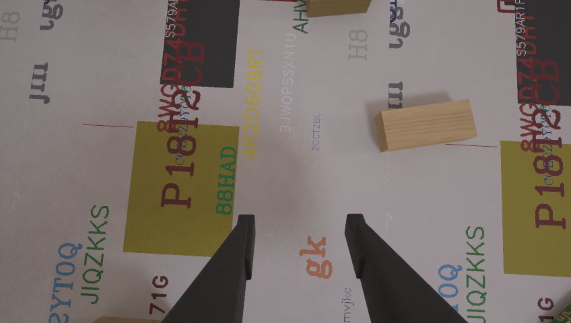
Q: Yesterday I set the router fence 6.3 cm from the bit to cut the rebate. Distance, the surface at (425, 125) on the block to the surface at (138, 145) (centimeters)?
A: 17.9
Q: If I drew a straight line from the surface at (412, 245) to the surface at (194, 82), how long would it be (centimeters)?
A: 17.4
